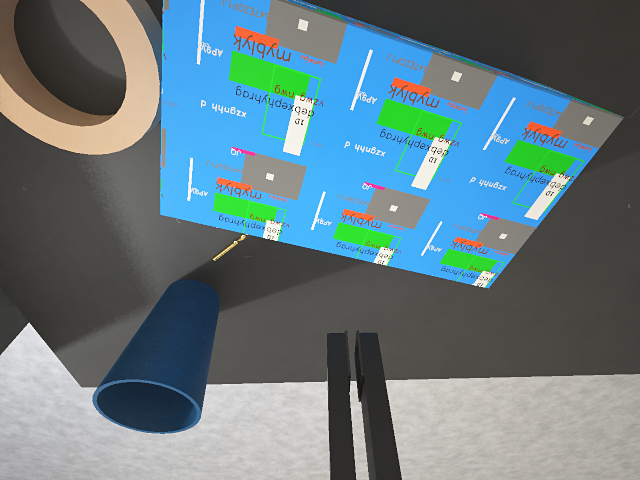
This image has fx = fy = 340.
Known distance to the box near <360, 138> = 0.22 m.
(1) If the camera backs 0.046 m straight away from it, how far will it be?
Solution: 0.266 m
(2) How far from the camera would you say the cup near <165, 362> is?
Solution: ~0.322 m
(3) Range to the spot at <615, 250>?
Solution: ~0.404 m
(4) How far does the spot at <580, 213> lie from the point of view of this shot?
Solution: ~0.374 m
